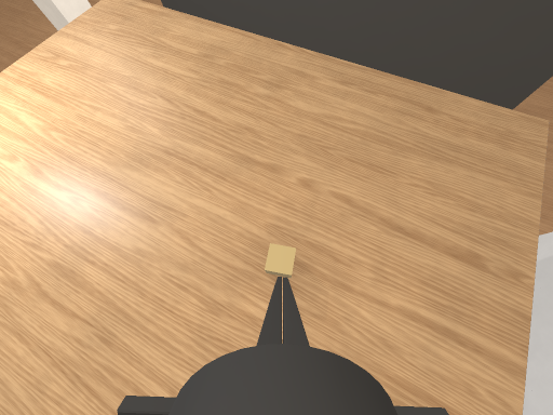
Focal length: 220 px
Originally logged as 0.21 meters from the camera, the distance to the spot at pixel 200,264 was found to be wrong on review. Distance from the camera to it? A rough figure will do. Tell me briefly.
The spot at pixel 200,264 sits about 0.27 meters away.
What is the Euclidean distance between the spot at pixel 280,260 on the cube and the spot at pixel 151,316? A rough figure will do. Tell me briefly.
I'd say 0.16 meters.
